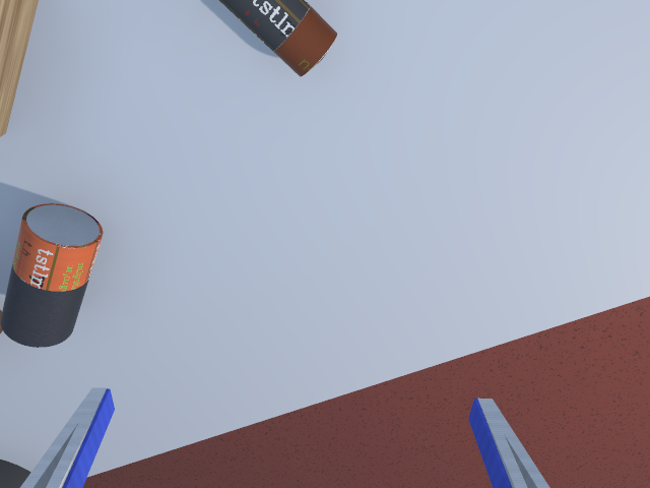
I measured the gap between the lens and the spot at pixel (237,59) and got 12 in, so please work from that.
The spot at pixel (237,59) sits 12 in from the camera.
